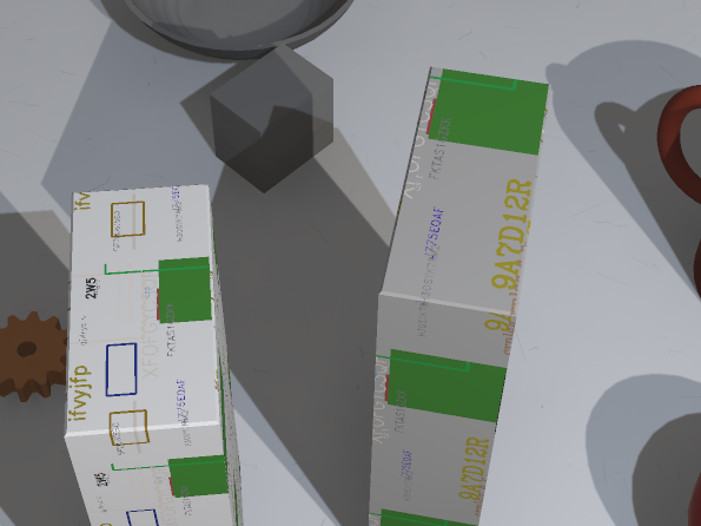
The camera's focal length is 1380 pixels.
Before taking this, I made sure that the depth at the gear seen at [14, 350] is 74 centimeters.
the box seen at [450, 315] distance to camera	51 centimeters
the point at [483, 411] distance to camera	55 centimeters
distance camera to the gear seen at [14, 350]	74 centimeters
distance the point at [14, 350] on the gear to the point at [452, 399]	29 centimeters
